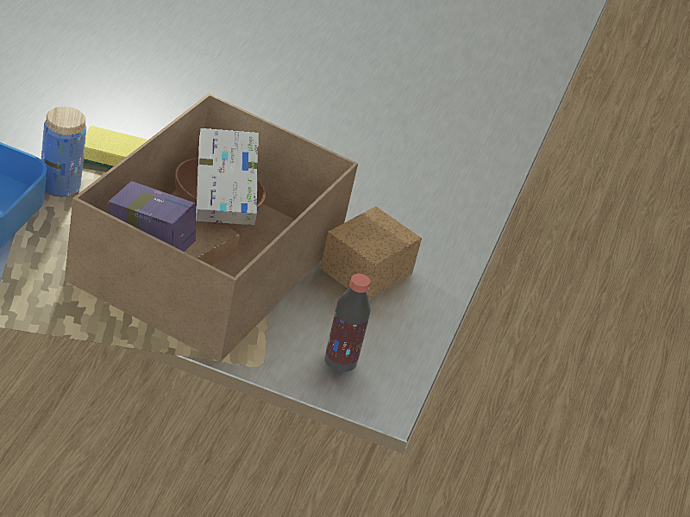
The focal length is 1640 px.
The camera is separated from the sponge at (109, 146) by 2.91 m.
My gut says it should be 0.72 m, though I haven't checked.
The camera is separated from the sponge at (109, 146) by 2.91 m.
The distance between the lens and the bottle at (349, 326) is 2.55 m.
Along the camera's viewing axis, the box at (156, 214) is 2.54 m out.
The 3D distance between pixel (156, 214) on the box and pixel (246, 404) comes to 1.11 m.
